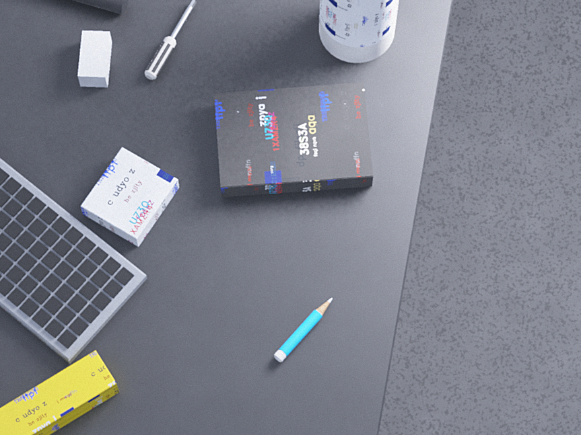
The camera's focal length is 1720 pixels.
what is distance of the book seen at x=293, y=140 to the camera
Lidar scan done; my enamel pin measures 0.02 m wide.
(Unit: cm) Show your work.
Physical size ≈ 17.0 cm
Edges: (217, 145), (368, 134)
Apparent size = √((368 - 217)² + (145 - 134)²) = 151 px
Distance = focal length × physical size / apparent size = 1720 × 17.0 / 151 = 193.6 cm
